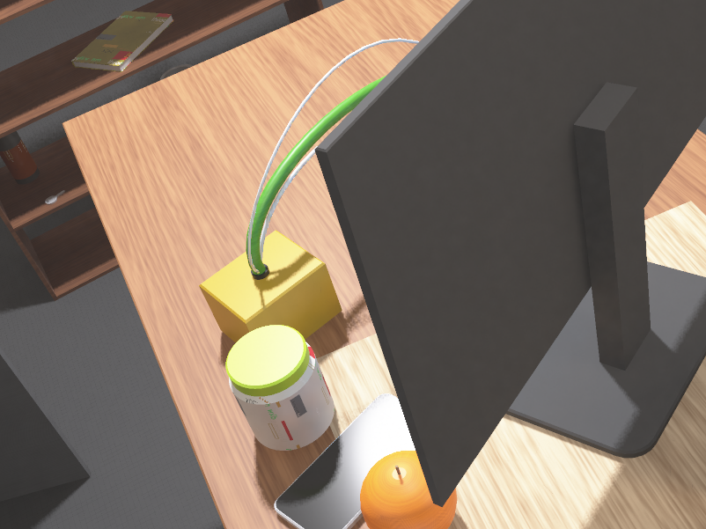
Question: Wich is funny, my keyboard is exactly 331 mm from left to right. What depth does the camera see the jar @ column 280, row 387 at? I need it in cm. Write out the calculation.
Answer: Actual size ≈ 7.8 cm
Edge pixels: (240, 407), (319, 368)
Size in the image = √((319 − 240)² + (407 − 368)²) = 88 px
Focal length ≈ 1020 px
Distance = focal length × actual size / size in the image = 1020 × 7.8 / 88 = 90.4 cm
